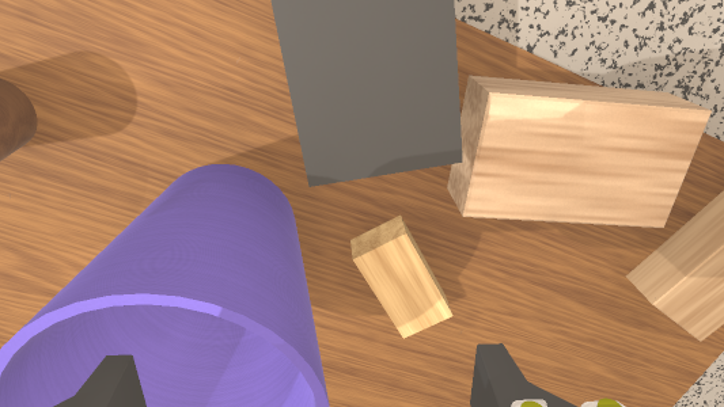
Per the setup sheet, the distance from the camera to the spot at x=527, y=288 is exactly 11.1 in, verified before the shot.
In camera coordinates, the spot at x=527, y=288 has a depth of 11.1 in.
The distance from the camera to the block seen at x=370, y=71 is 6.6 in.
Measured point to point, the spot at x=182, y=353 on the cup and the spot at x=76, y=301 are 4.1 in apart.
